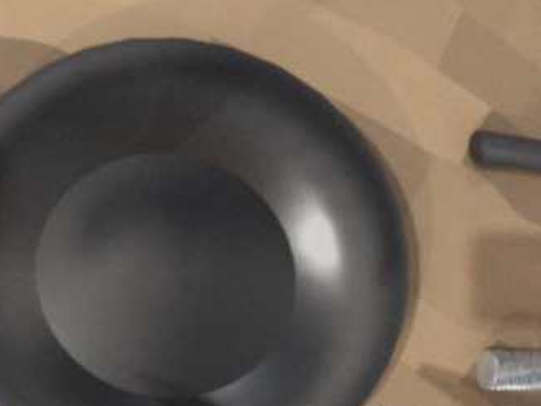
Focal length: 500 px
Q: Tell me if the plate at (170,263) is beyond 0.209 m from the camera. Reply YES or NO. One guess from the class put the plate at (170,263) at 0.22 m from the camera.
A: NO
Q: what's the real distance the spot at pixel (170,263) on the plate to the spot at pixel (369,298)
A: 0.068 m
